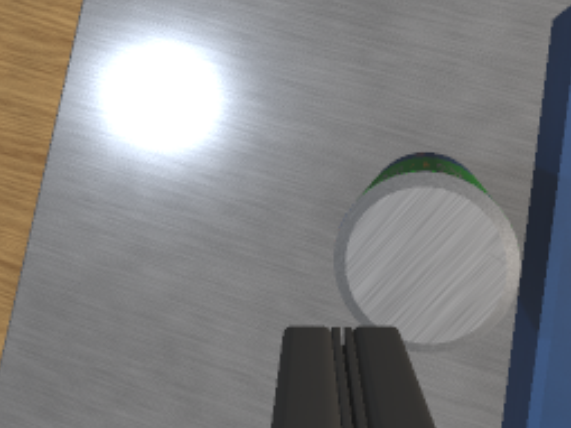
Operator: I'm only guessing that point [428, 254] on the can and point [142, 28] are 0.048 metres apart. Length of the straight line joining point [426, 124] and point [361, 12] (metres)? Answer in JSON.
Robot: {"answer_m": 0.06}
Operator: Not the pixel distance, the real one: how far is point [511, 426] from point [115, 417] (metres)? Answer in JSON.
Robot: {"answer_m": 0.196}
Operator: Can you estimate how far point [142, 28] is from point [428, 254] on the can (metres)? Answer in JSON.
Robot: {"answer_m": 0.211}
